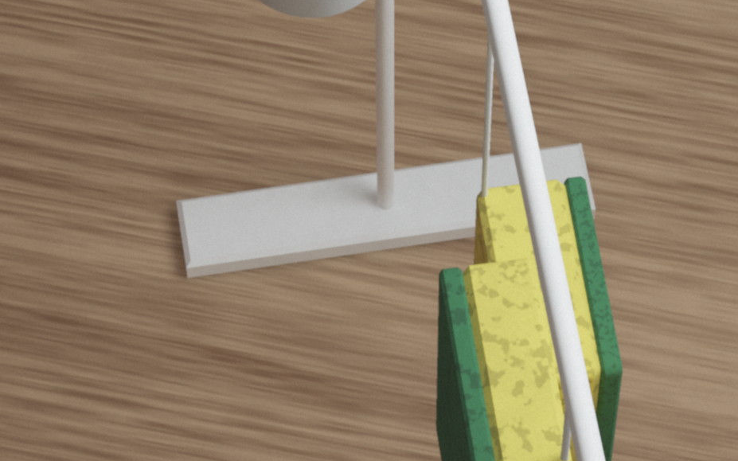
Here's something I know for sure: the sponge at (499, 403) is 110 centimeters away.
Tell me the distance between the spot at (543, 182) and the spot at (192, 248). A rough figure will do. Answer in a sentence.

The vector from the spot at (543, 182) to the spot at (192, 248) has a length of 60 centimeters.

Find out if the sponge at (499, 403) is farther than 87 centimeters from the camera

yes

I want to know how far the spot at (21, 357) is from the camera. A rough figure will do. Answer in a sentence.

Relative to the camera, the spot at (21, 357) sits at a depth of 164 centimeters.

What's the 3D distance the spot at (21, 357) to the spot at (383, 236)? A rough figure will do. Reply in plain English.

Straight-line distance, the spot at (21, 357) to the spot at (383, 236): 18 centimeters.

